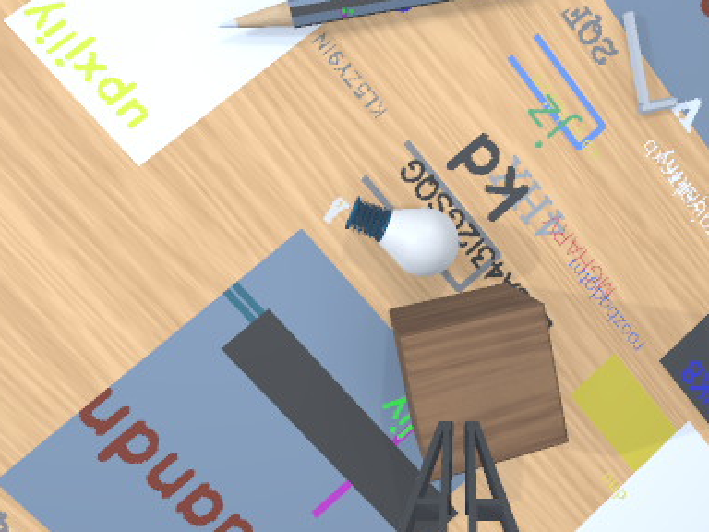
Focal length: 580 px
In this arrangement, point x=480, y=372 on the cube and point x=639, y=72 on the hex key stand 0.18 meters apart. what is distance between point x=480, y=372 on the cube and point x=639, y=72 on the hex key 0.18 meters
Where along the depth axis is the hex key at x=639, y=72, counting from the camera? 0.28 meters
